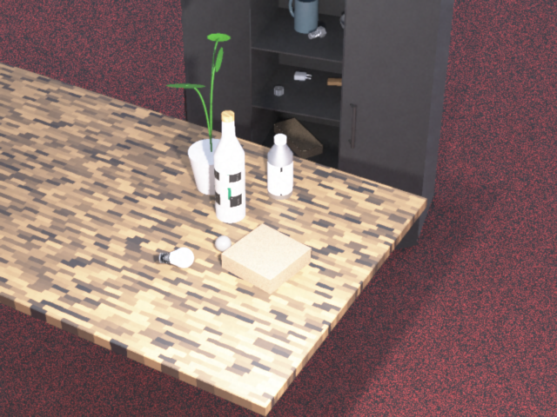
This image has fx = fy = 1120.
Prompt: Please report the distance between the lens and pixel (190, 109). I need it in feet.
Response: 11.6ft

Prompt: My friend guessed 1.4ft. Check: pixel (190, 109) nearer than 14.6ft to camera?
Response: yes

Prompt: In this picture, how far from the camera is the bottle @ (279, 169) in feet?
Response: 9.4ft

